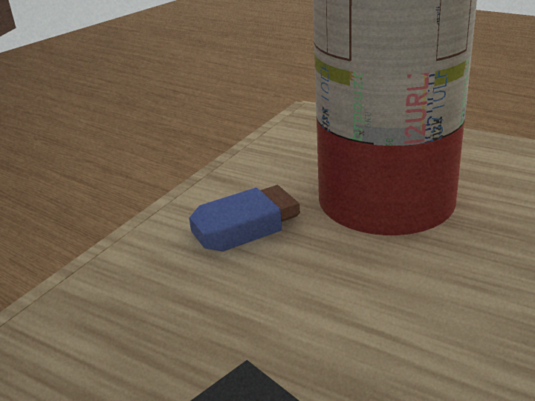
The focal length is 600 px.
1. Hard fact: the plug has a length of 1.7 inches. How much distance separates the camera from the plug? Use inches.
Depth: 9.2 inches.
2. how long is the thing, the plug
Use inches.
That's given as 1.7 inches.
